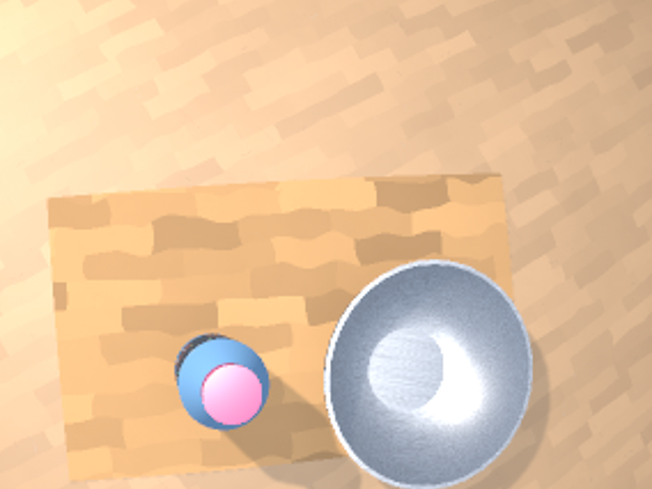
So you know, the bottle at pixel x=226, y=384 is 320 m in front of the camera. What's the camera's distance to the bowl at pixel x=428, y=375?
490 mm.
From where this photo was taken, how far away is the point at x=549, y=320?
527 mm.
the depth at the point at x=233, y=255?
466 mm.
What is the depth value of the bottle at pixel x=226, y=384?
Roughly 323 mm. The 320 m figure must have the wrong number or unit.
